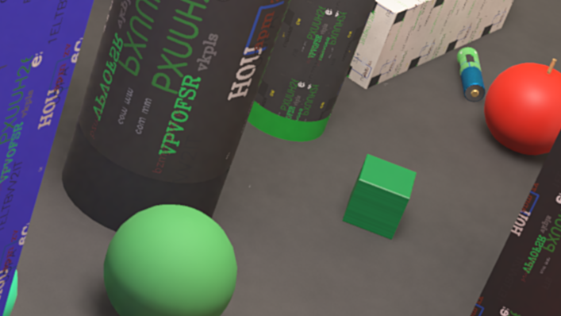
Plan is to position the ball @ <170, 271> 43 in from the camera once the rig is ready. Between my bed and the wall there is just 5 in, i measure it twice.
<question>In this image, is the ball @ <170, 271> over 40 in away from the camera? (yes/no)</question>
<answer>No</answer>
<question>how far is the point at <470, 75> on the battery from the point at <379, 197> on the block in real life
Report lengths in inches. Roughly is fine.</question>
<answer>8 in</answer>
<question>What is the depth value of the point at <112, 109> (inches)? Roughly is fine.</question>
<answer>36 in</answer>
